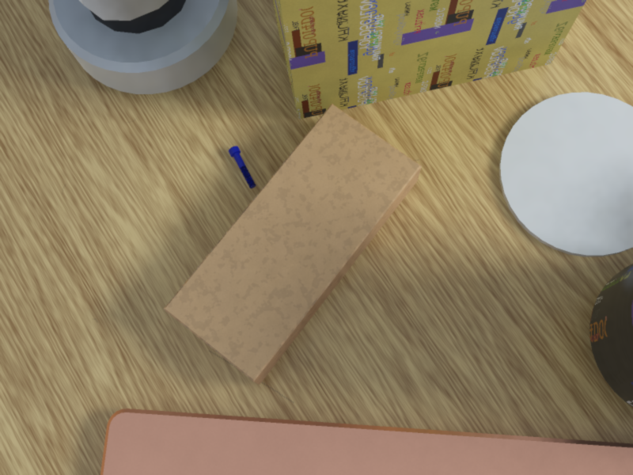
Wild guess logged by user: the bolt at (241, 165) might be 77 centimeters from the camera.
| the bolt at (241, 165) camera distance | 41.8 centimeters |
